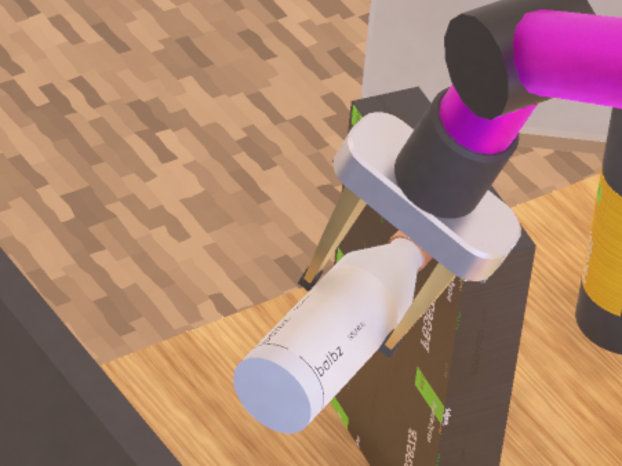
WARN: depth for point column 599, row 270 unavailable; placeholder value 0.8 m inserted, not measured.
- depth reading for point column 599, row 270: 2.26 m
